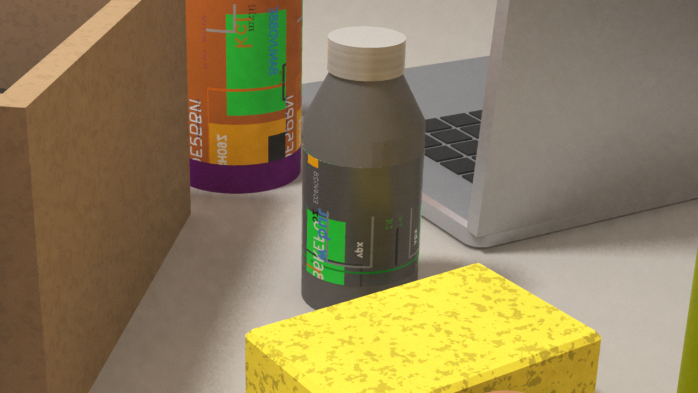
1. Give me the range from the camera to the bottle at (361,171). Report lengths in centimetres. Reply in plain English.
It's roughly 49 cm from the lens.
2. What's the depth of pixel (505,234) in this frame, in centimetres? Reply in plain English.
Roughly 57 cm from the viewpoint.
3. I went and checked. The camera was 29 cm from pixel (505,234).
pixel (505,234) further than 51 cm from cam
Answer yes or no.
no
